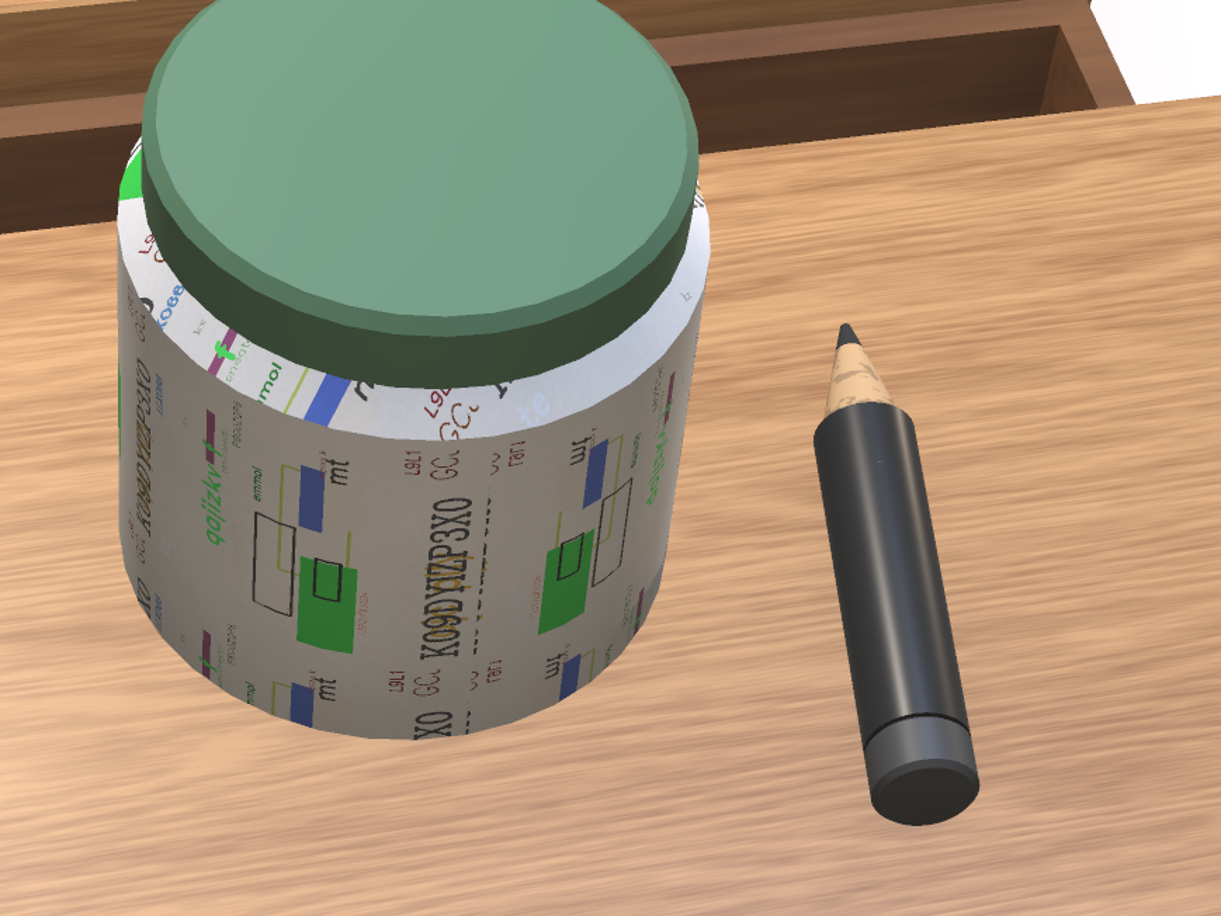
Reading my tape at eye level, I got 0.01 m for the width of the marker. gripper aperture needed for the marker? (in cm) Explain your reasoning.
Actual size = 1.0 cm, as given
There's nothing to calculate: the width is 1.0 cm.
